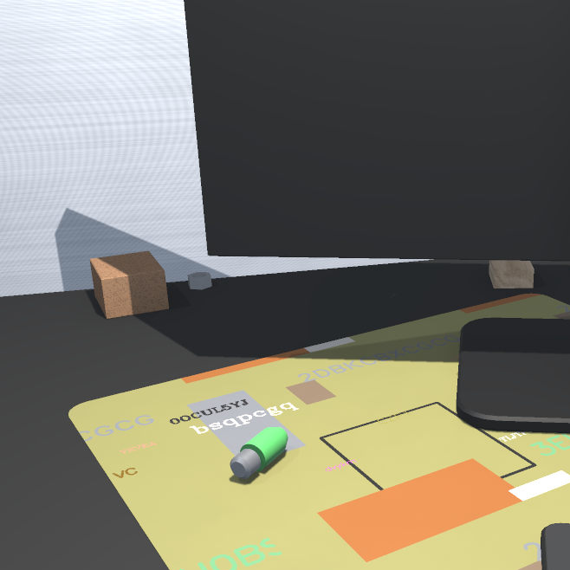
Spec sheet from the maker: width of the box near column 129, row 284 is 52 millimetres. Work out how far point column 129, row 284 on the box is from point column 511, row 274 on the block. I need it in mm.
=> 289 millimetres.
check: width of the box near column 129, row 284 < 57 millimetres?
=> Yes.
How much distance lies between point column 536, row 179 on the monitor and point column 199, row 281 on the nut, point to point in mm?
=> 314 millimetres.
